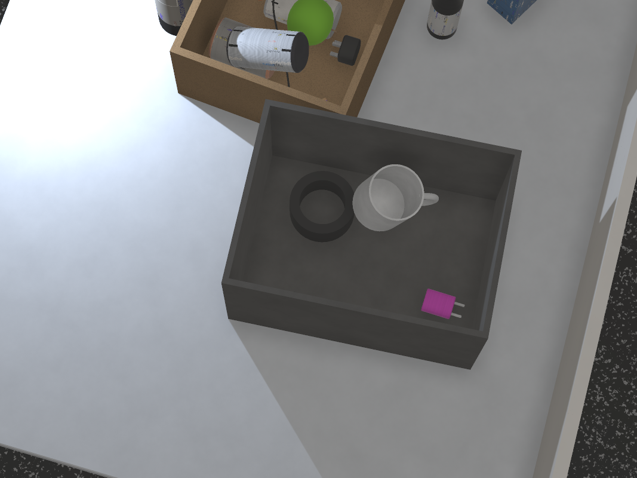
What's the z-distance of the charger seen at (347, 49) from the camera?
approx. 2.39 metres
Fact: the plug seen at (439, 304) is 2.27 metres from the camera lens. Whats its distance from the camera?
2.27 metres
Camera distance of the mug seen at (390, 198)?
approx. 2.3 metres
